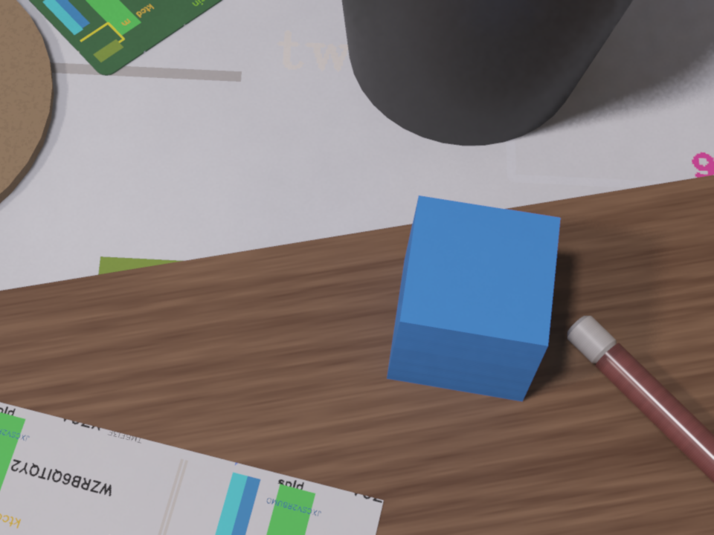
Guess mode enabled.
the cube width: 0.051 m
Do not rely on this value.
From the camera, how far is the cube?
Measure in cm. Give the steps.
Real span: about 3.4 cm
Edge pixels: (400, 287), (550, 311)
Apparent span = sqrt((550 - 400)^2 + (311 - 287)^2) = 152 px
Focal length: about 1460 px
Distance = focal length * real span / apparent span = 1460 * 3.4 / 152 = 32.7 cm
